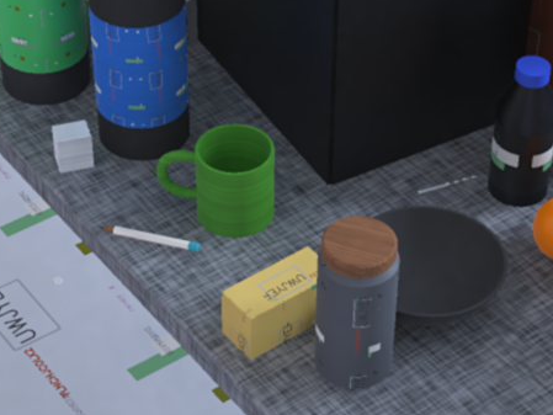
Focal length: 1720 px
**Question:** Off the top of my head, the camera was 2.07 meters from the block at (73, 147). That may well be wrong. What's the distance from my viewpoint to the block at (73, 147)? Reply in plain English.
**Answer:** The z-distance from the camera to the block at (73, 147) is 1.6 meters.

